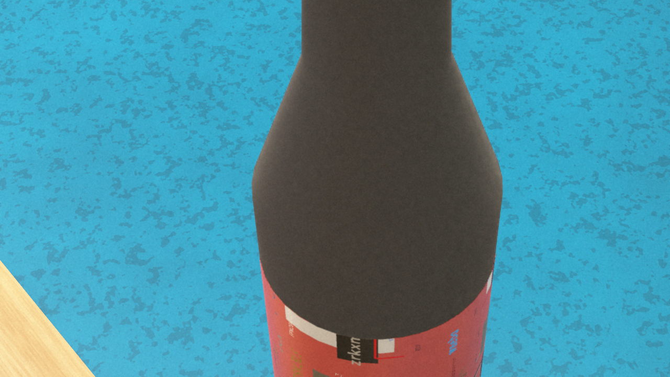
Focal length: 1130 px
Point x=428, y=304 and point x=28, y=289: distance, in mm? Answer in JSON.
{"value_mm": 214}
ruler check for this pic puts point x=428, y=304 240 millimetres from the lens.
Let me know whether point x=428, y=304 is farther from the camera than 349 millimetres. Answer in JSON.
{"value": false}
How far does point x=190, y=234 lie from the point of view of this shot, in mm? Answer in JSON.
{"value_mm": 406}
